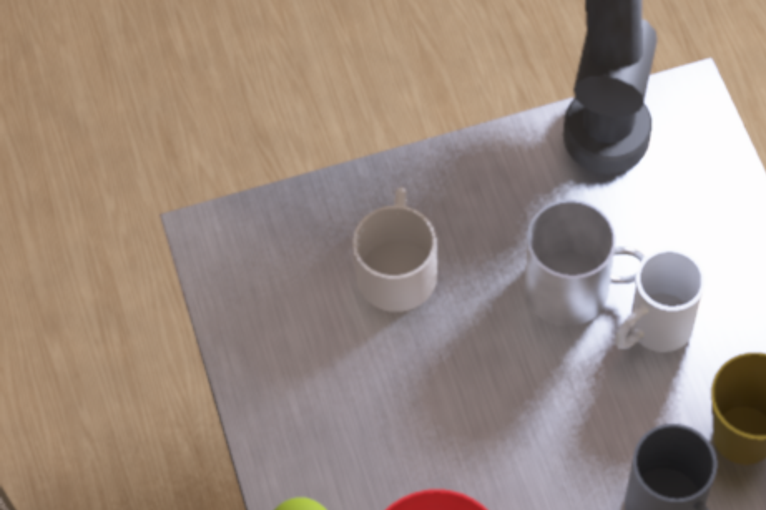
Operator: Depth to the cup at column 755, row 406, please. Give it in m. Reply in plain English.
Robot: 1.89 m.
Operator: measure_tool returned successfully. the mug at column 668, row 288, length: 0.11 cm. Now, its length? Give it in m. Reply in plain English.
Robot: I think there's been a mix-up: it looks like 0.11 m, not 0.11 cm.
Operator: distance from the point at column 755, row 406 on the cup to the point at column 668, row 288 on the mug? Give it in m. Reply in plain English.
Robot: ~0.15 m
